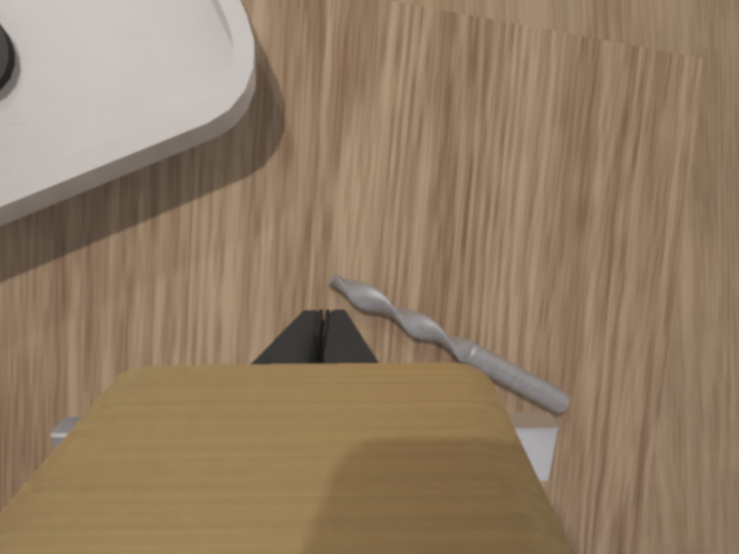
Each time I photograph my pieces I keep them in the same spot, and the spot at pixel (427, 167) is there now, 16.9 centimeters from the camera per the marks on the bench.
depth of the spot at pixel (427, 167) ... 16.9 centimeters
